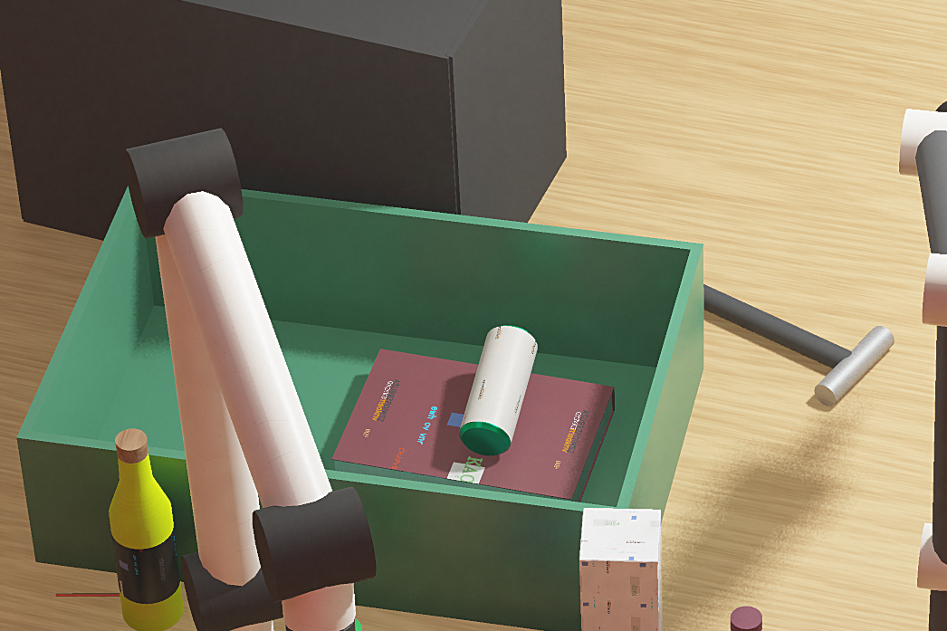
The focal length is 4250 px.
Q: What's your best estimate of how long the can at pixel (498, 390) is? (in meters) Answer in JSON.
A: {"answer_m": 0.14}
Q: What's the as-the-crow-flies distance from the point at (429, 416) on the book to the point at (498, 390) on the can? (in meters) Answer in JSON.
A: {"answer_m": 0.1}
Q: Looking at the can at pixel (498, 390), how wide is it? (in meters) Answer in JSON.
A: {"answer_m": 0.05}
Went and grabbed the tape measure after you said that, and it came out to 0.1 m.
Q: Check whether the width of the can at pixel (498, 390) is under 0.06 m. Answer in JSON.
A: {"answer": false}
